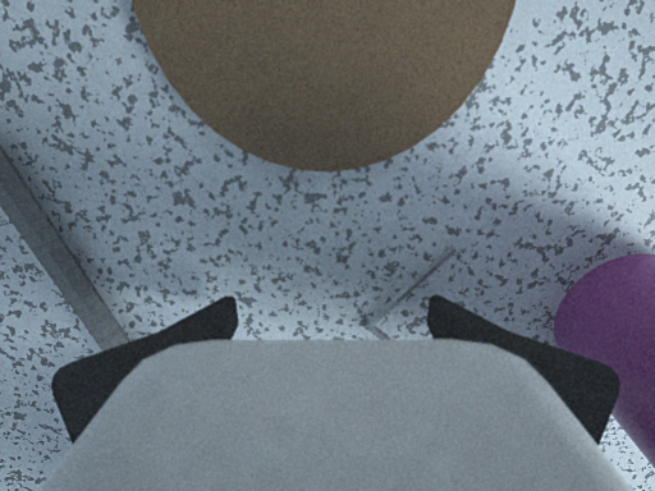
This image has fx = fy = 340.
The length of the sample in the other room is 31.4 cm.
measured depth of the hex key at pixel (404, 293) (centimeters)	12.2
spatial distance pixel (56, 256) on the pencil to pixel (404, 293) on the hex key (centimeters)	11.7
